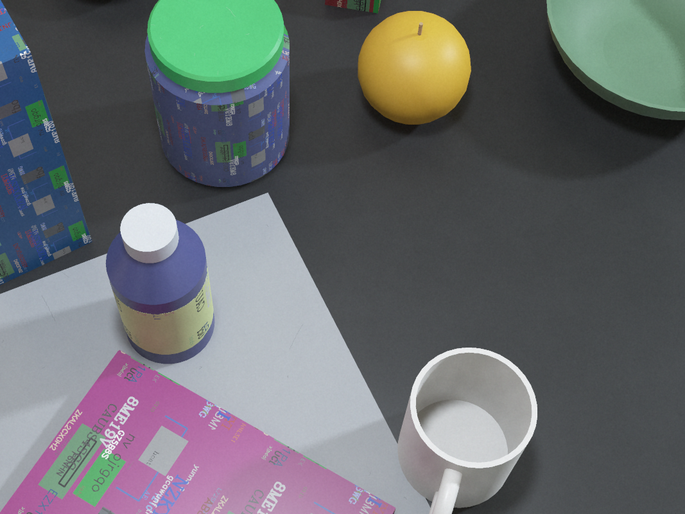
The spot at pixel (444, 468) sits 58.2 cm from the camera.
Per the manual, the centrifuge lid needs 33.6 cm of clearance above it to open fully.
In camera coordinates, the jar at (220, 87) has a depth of 63.9 cm.
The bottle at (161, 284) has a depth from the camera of 59.2 cm.
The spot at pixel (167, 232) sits 57.7 cm from the camera.
